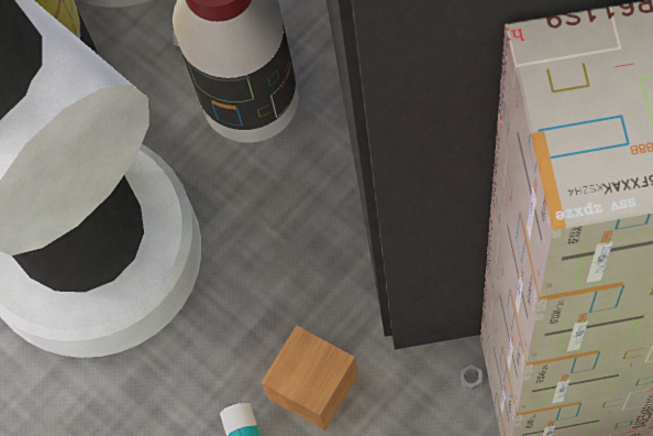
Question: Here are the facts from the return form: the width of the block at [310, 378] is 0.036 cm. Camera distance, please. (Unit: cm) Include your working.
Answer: 0.036 cm can't be right, so I'll go by the picture.
Physical size ~ 3.6 cm
Edges: (277, 357), (344, 397)
Size in pixels = sqrt((344 - 277)**2 + (397 - 357)**2) = 78 px
Focal length ~ 1480 px
Distance from the camera = focal length * physical size / size in pixels = 1480 * 3.6 / 78 = 68.3 cm
